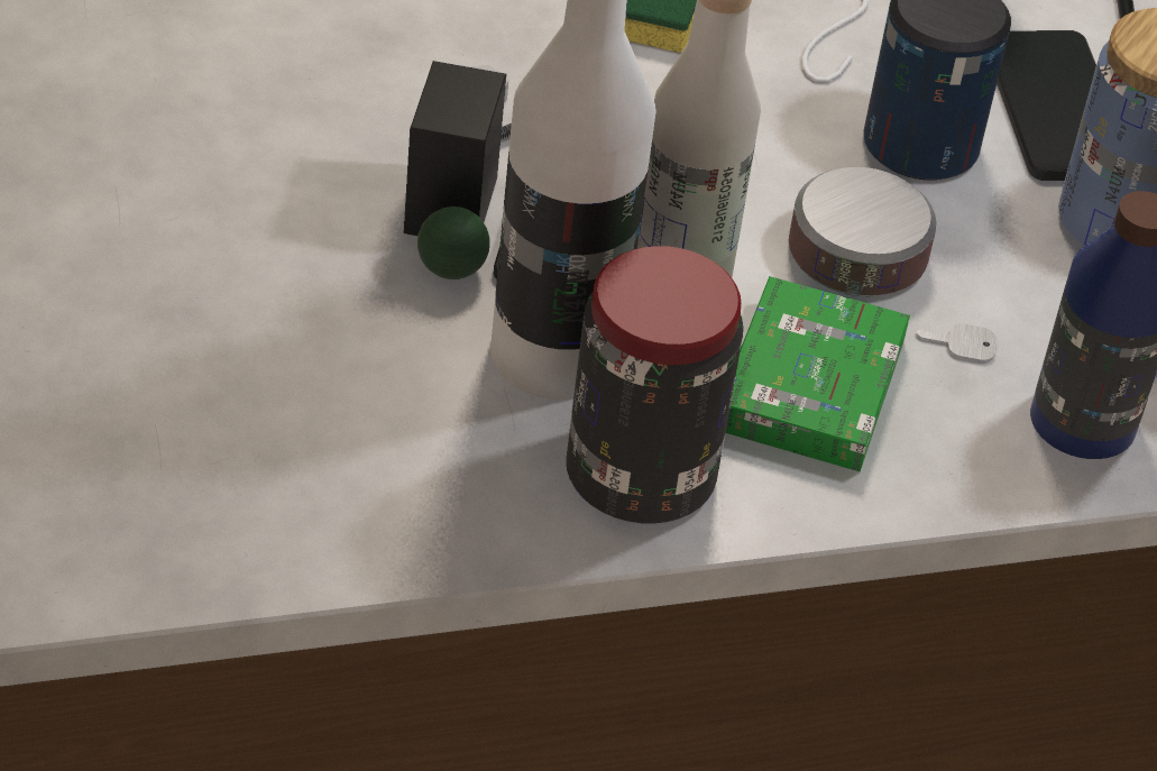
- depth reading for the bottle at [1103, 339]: 1.53 meters.
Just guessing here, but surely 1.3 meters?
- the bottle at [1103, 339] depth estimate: 1.53 meters.
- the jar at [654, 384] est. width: 0.08 meters.
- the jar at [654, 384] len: 0.15 meters.
